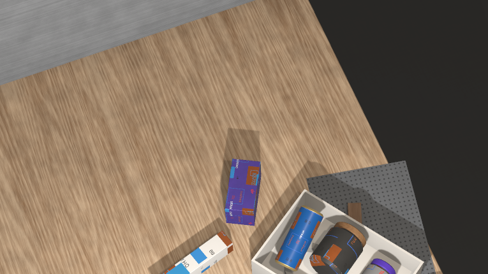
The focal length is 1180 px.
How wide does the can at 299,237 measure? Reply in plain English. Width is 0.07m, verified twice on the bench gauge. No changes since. 0.07m wide.
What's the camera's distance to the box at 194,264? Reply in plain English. That's 3.35m.
